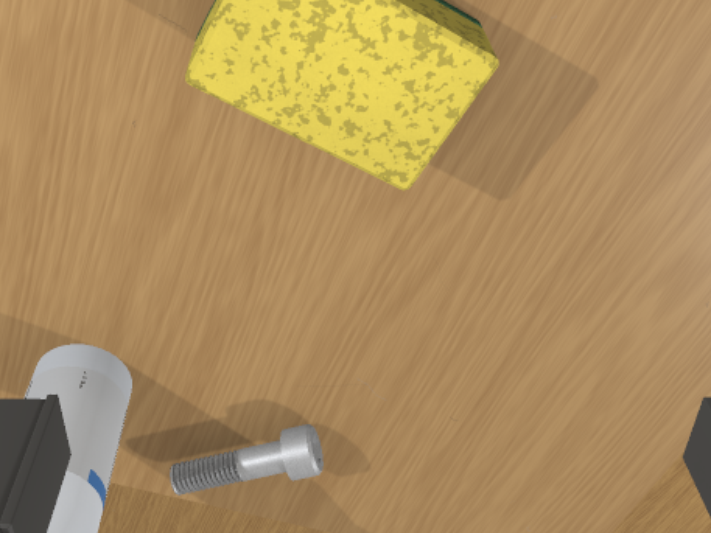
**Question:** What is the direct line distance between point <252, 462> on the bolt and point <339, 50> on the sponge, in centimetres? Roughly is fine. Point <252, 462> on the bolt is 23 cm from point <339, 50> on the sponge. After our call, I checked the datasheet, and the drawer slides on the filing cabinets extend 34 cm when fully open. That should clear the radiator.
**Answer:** 23 cm

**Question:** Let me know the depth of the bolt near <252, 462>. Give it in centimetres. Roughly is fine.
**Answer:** 43 cm

